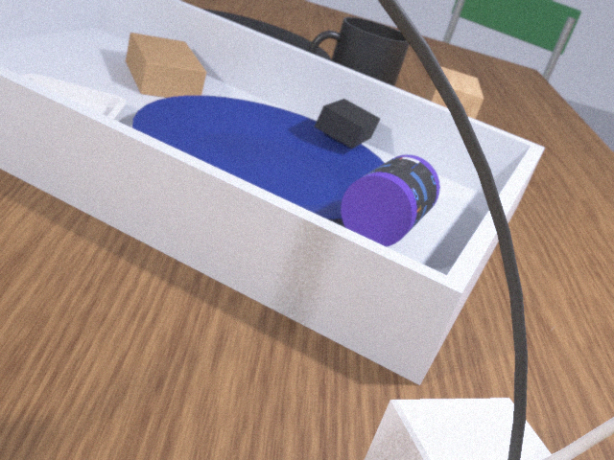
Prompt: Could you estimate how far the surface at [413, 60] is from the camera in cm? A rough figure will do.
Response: 134

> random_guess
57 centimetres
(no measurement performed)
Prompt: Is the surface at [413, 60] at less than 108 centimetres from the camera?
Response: No

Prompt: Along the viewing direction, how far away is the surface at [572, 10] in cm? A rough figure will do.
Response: 243

